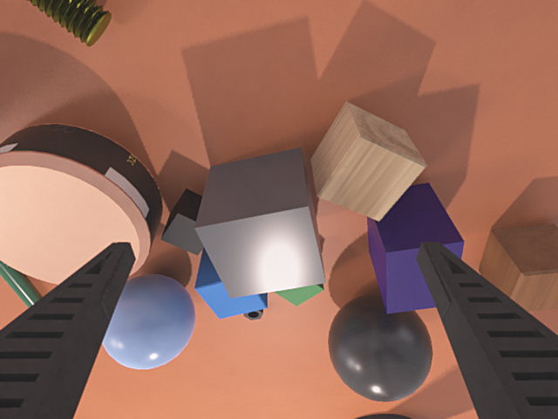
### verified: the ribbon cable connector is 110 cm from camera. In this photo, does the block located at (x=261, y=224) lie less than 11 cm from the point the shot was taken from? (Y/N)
N

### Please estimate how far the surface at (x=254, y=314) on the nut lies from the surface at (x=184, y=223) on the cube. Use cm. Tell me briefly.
Close to 11.1 cm.

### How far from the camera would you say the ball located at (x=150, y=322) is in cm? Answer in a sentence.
The ball located at (x=150, y=322) sits about 19.9 cm away.

